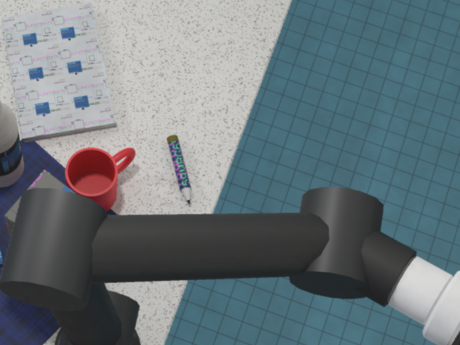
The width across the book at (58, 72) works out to 0.13 m.
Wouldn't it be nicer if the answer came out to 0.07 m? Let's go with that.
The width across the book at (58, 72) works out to 0.13 m.
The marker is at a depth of 1.45 m.
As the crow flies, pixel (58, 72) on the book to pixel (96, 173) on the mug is 0.15 m.
